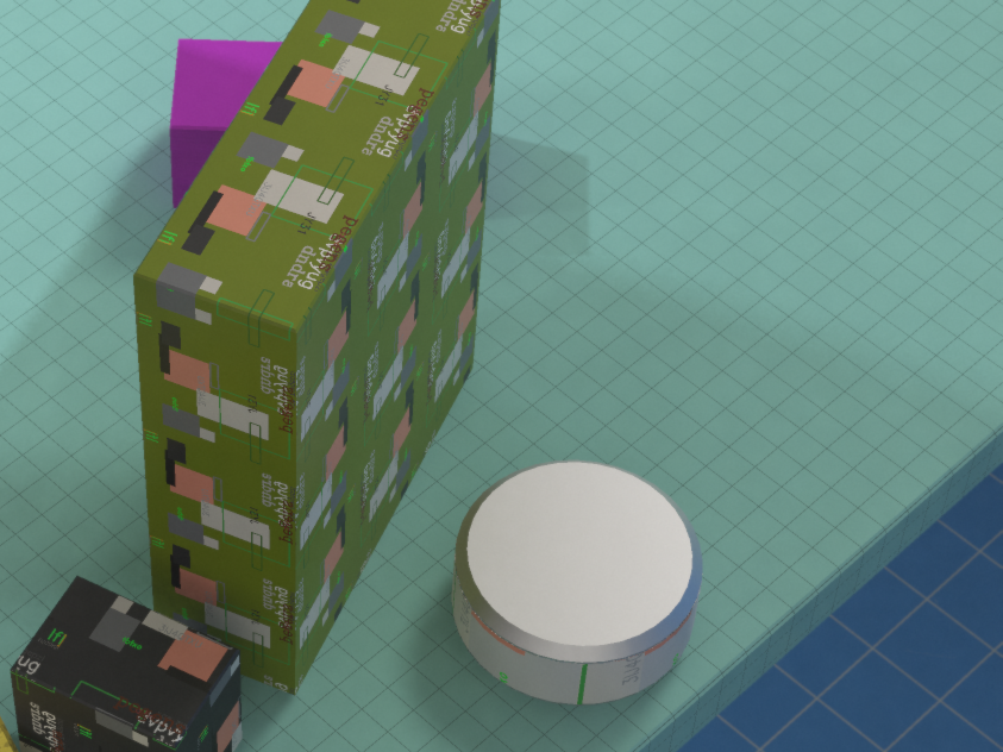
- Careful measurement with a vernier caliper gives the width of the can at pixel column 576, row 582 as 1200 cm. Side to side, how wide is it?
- Roughly 8.3 cm. The 1200 cm figure must have the wrong number or unit.
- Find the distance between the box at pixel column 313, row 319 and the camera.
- Around 91.5 cm.
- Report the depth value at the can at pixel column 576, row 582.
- It's about 104.6 cm away.
